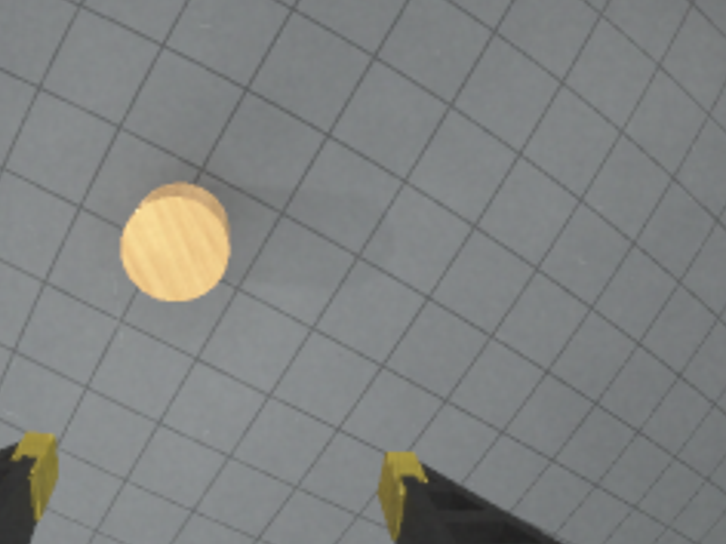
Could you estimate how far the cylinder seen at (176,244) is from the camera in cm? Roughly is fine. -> Around 26 cm.
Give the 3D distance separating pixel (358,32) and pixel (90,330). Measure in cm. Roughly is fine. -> Around 18 cm.
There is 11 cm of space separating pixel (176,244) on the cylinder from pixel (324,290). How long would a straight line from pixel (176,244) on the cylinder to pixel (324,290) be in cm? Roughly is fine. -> 11 cm.
